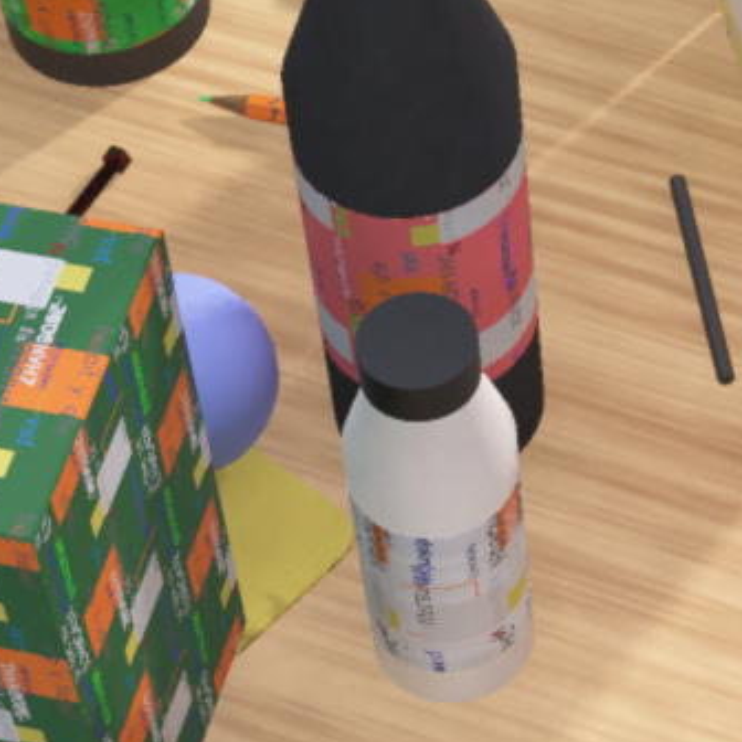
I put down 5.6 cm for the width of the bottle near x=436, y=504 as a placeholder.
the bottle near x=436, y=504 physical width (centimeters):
4.2
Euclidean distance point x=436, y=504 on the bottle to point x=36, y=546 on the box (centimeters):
12.6
